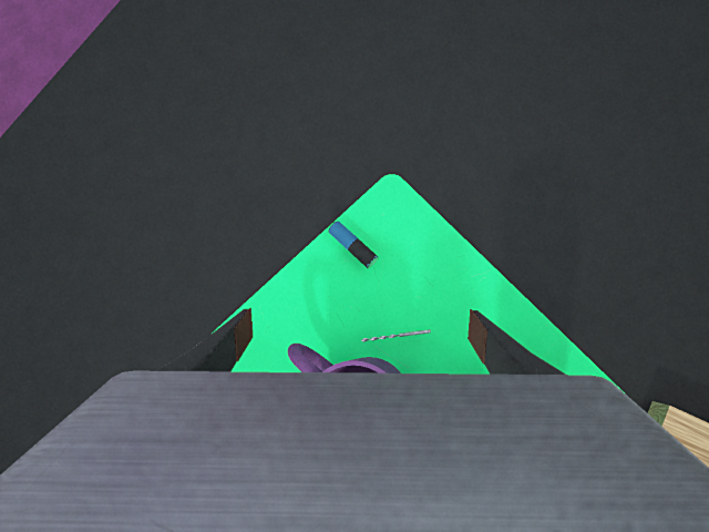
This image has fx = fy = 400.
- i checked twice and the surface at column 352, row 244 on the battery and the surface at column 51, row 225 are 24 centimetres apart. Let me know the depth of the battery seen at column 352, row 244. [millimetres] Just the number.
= 253
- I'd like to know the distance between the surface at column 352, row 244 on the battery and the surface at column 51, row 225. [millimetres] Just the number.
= 240
